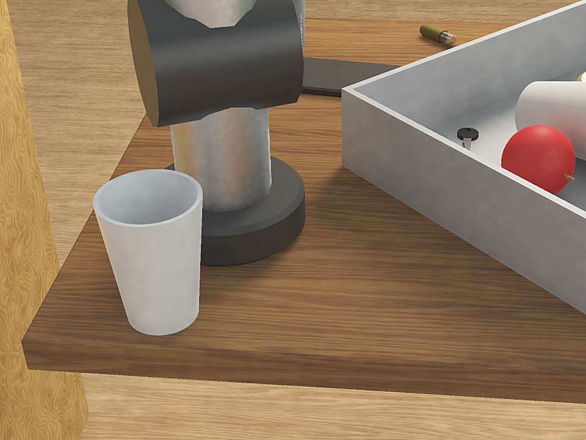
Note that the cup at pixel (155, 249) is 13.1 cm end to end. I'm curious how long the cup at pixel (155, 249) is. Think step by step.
True size = 13.1 cm (as stated)
No estimate is needed, so the answer is 13.1 cm.
